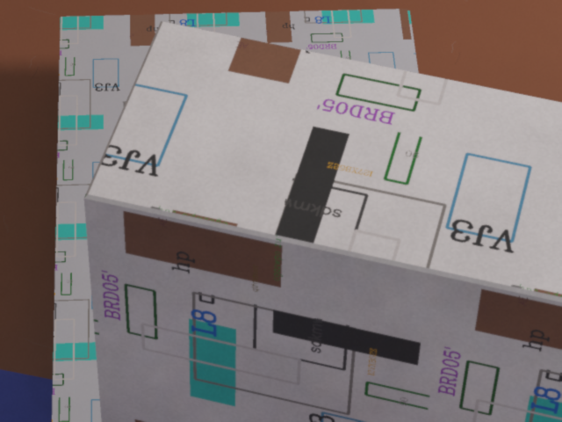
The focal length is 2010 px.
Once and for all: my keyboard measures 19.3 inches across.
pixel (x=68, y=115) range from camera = 29.5 inches.
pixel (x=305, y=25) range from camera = 30.8 inches.
